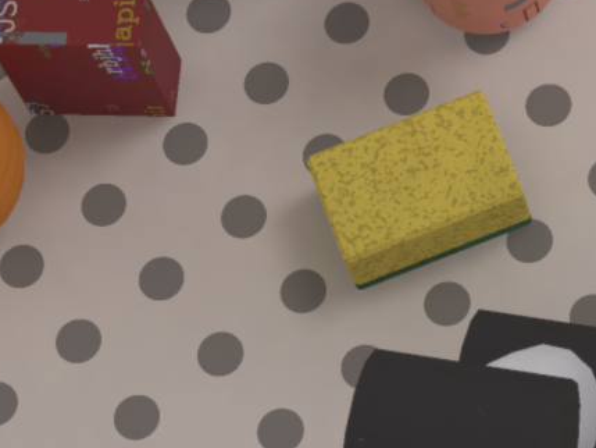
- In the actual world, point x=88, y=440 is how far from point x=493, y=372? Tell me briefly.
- Looks like 0.37 metres.
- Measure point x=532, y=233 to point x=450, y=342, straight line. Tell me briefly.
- approx 0.06 metres
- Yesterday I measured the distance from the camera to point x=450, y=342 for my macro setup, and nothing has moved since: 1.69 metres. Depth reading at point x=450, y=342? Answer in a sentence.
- The camera is 1.69 metres from point x=450, y=342.
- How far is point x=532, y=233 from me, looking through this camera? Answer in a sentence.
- That's 1.7 metres.
